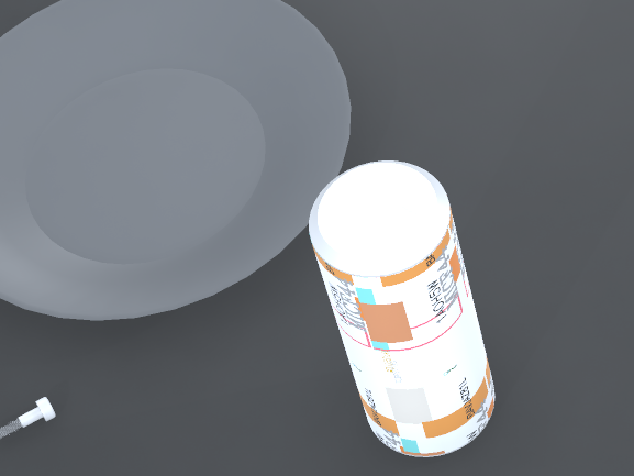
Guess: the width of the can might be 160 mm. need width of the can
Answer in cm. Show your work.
Distance from the camera ≈ 102.9 cm
Edges: (339, 325), (470, 292)
Size in the image = √((470 − 339)² + (325 − 292)²) = 135 px
Focal length ≈ 2710 px
True size = distance from the camera × size in the image / focal length = 102.9 × 135 / 2710 = 5.1 cm
